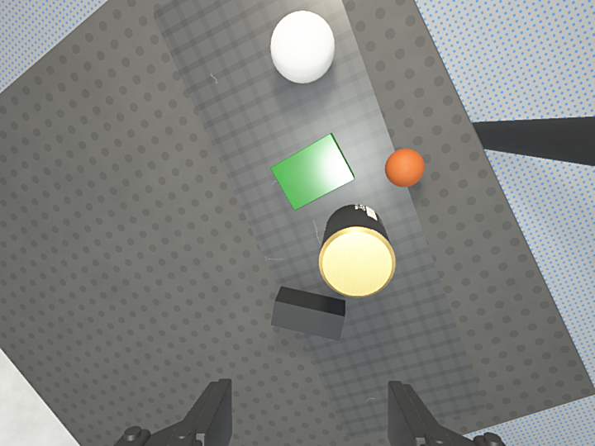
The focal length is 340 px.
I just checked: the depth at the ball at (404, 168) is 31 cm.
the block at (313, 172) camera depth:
33 cm.
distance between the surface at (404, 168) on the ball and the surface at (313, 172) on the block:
8 cm.
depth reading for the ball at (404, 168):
31 cm.
